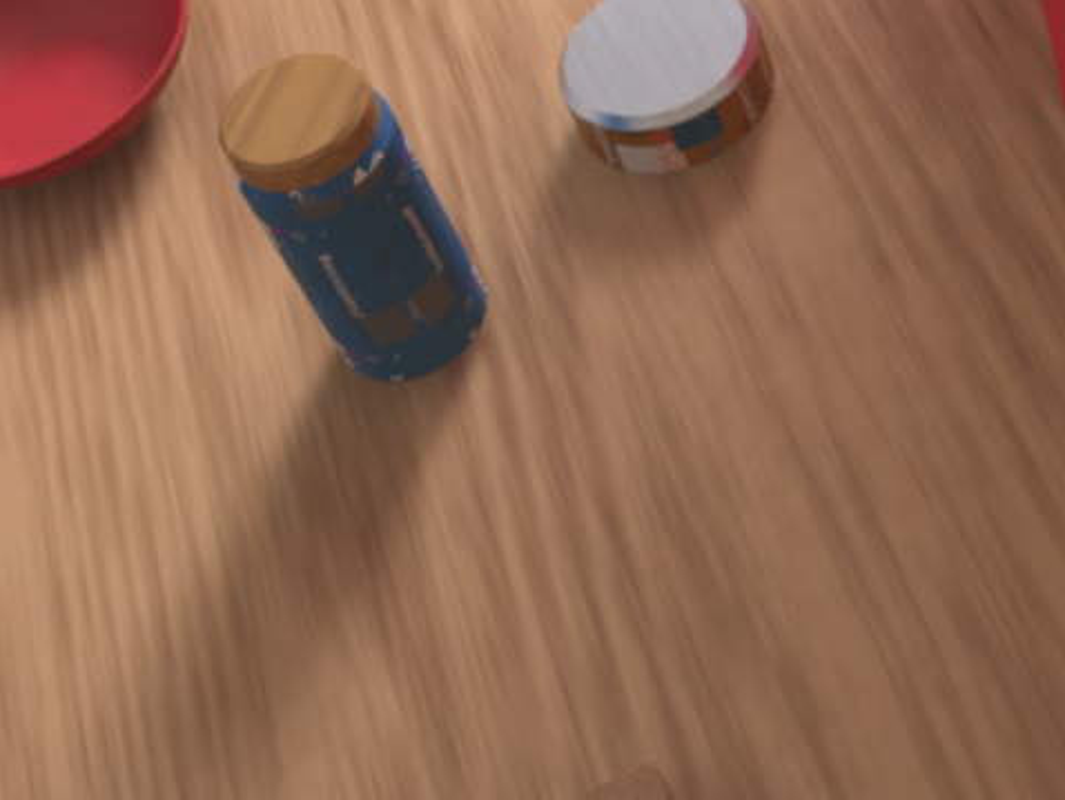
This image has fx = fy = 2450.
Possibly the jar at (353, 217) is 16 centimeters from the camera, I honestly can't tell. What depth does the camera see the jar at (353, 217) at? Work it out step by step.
Actual size ~ 6.1 cm
Opposite edges: (283, 261), (425, 172)
Size in pixels = sqrt((425 - 283)**2 + (261 - 172)**2) = 168 px
Distance from the camera = focal length * actual size / size in pixels = 2450 * 6.1 / 168 = 89.0 cm
